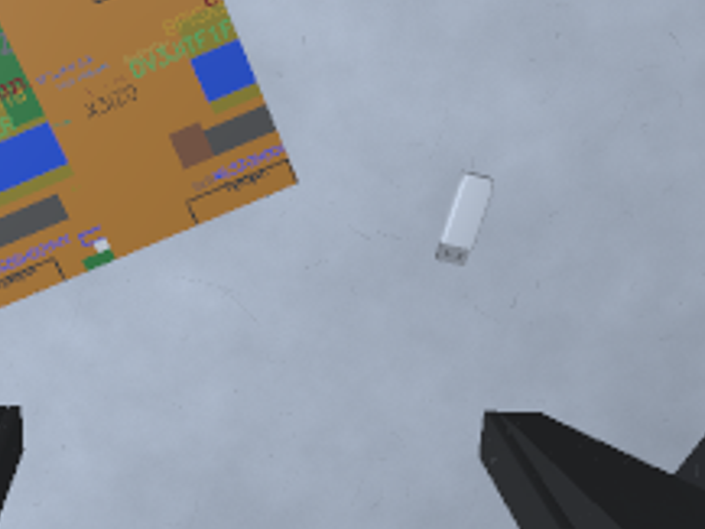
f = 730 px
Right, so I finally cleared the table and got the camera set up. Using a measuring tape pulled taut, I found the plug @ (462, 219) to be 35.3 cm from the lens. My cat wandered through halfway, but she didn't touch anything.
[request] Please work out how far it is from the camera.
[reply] The depth is 35.3 cm.
